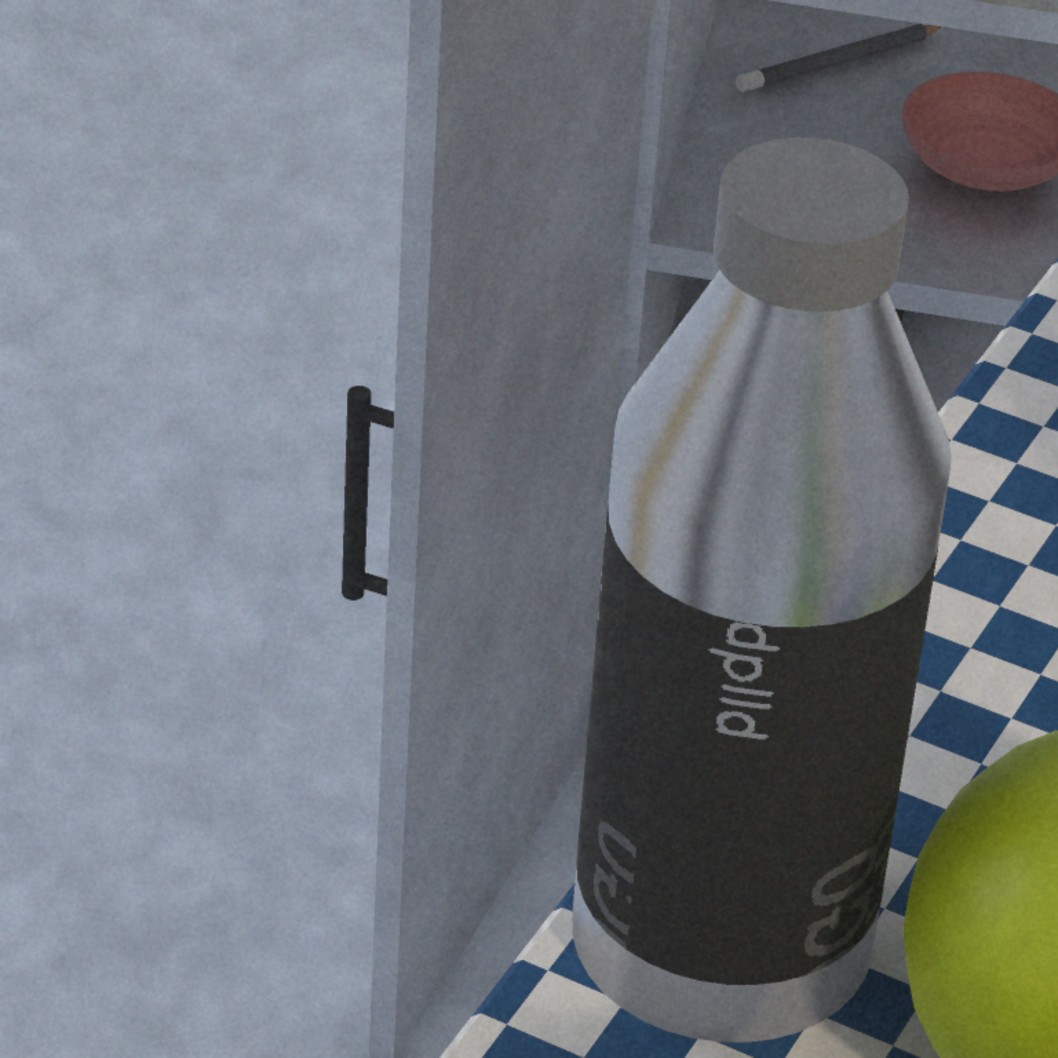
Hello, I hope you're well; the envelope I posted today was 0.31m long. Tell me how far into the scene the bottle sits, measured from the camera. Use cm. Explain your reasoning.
Physical size ≈ 5.5 cm
Endpoints: (603, 573), (928, 605)
Size in pixels = sqrt((928 - 603)^2 + (605 - 573)^2) = 327 px
Focal length ≈ 3660 px
Distance = focal length * physical size / size in pixels = 3660 * 5.5 / 327 = 61.6 cm
